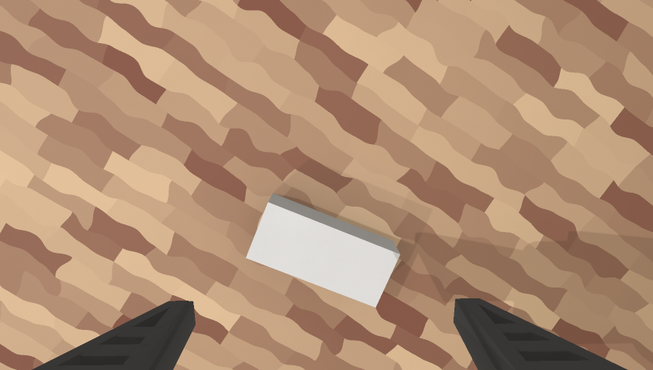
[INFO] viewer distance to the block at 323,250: 212 millimetres.
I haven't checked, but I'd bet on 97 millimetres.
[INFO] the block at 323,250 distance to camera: 212 millimetres.
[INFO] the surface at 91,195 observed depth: 227 millimetres.
